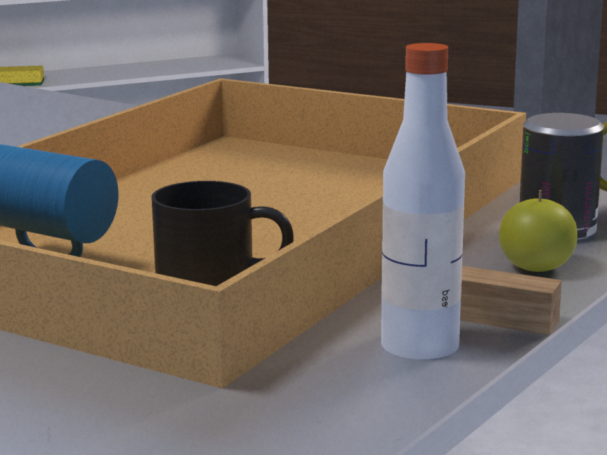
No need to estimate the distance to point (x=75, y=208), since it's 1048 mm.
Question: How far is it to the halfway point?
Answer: 524 mm

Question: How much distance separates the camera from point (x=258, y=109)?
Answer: 1524 mm

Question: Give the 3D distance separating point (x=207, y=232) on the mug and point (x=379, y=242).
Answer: 157 mm

